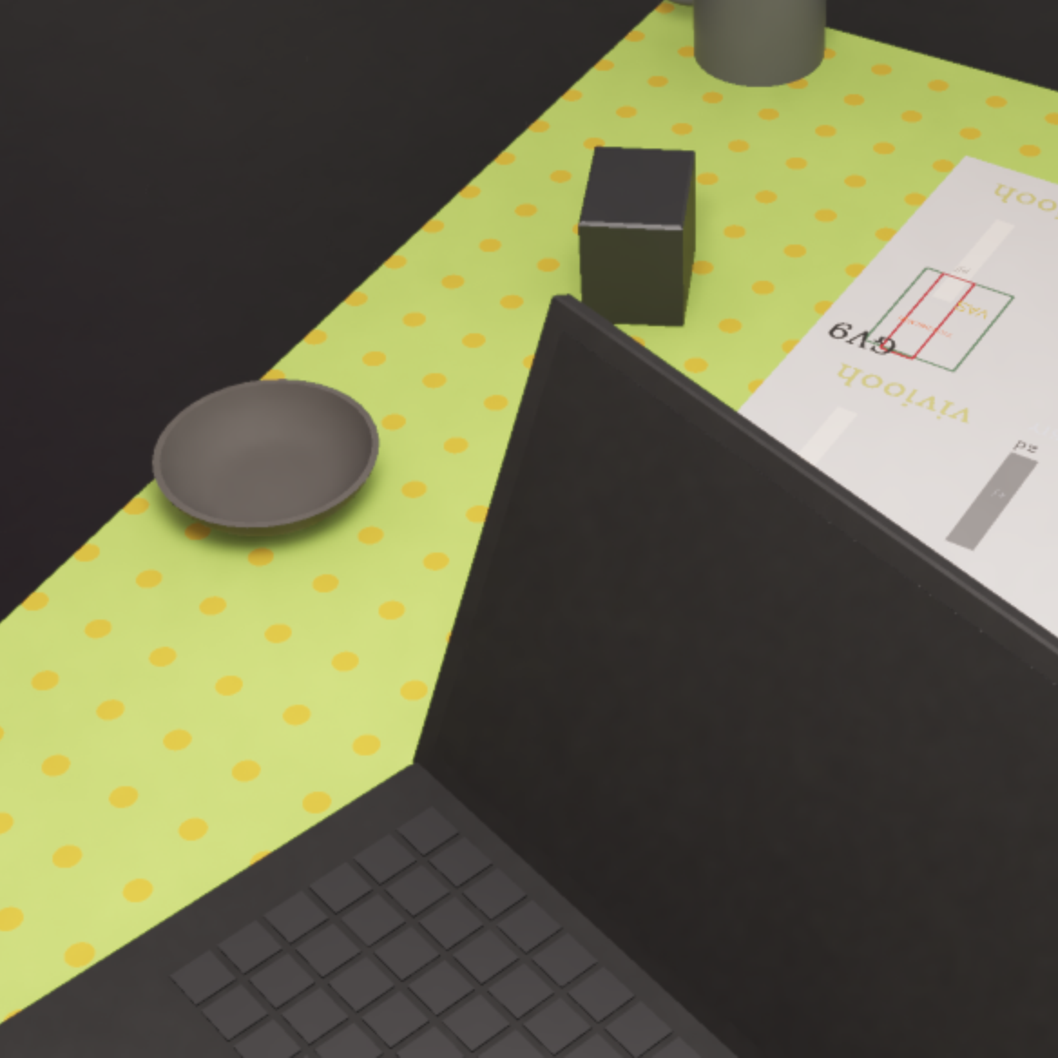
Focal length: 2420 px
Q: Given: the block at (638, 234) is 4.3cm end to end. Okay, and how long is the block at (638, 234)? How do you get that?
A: True span = 4.3 cm (as stated)
Answer: 4.3 cm
